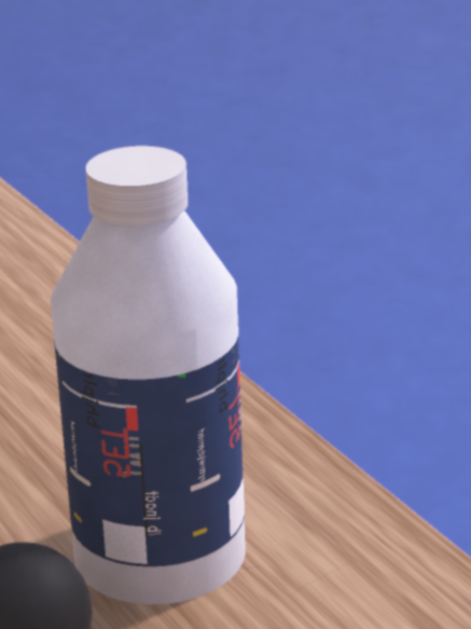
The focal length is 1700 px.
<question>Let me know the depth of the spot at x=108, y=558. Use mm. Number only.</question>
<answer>548</answer>
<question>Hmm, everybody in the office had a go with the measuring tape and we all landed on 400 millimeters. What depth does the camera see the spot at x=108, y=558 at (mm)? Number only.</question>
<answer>400</answer>
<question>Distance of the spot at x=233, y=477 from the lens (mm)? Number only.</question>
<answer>400</answer>
